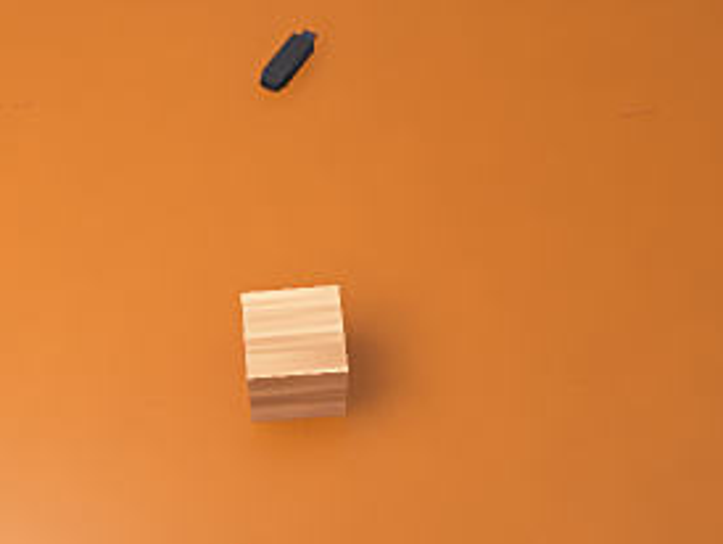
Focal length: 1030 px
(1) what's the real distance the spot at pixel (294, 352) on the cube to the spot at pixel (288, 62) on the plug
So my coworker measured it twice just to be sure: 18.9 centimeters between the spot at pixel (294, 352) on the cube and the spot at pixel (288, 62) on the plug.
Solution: Straight line: 18.9 centimeters.
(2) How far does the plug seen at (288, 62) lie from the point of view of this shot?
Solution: That's 53.6 centimeters.
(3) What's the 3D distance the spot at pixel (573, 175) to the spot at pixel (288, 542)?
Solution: It comes to 22.7 centimeters.
